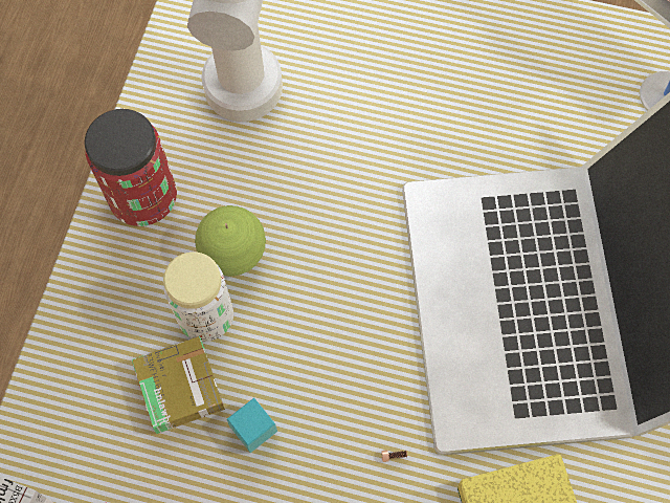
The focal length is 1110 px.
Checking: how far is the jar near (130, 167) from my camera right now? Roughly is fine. 116 cm.
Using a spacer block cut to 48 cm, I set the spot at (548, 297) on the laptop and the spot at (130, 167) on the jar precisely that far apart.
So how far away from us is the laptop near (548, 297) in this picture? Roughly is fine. 124 cm.
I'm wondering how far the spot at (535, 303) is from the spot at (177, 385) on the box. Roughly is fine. 40 cm.
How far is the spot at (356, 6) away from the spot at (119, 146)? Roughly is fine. 40 cm.
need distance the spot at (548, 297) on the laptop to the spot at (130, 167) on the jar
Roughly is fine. 48 cm.
